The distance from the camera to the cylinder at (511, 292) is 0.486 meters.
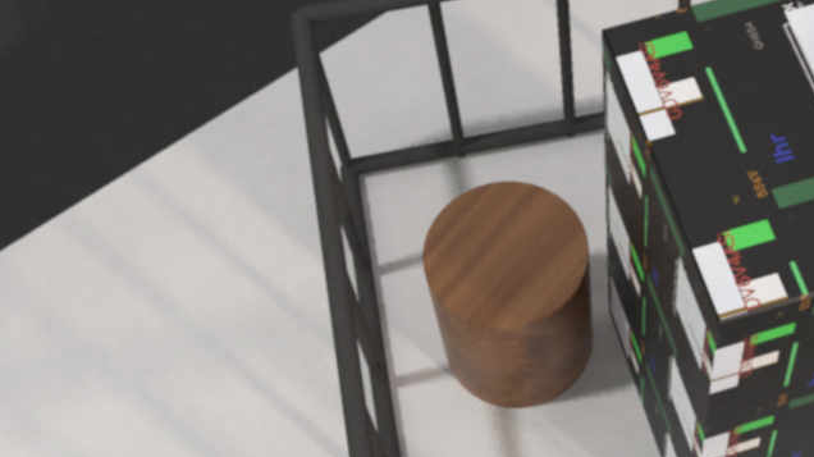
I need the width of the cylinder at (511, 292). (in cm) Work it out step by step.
Depth ≈ 48.6 cm (given)
Edges: (432, 298), (590, 291)
Apparent size = √((590 - 432)² + (298 - 291)²) = 158 px
Focal length ≈ 1470 px
True size = depth · apparent size / focal length = 48.6 · 158 / 1470 = 5.2 cm
